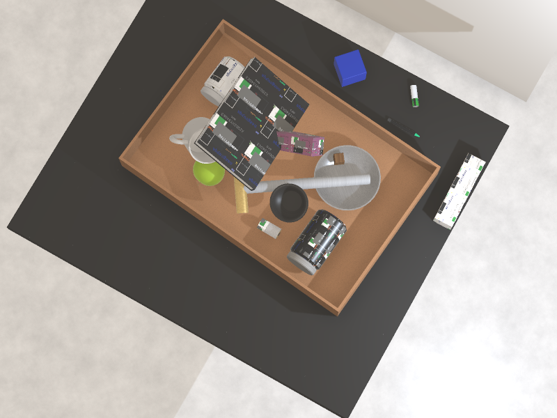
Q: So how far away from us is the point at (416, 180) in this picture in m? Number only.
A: 3.46
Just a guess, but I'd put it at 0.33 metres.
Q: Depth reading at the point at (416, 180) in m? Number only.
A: 3.46
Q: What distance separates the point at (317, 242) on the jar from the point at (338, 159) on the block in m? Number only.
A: 0.21
